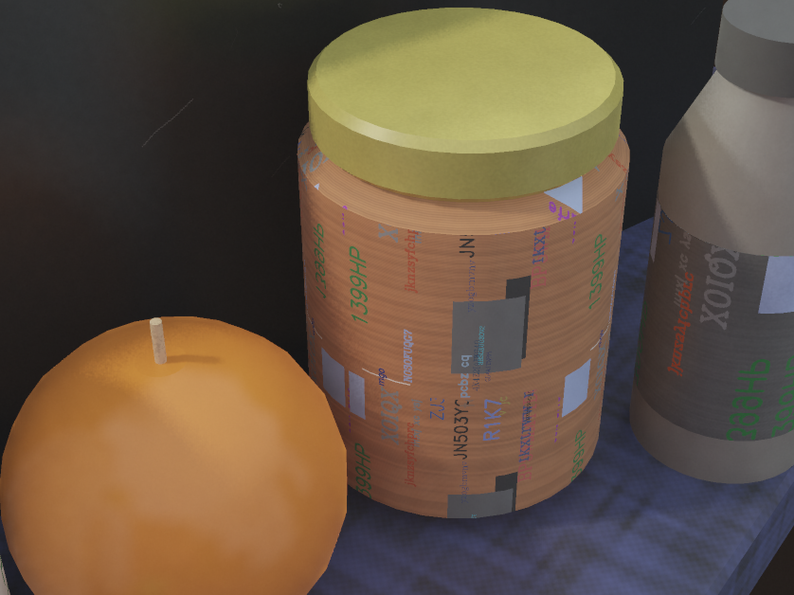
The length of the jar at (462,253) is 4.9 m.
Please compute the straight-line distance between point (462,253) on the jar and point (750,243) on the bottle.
About 2.8in.
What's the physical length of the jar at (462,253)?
I think there's been a mix-up: it looks like 4.9in, not 4.9 m.
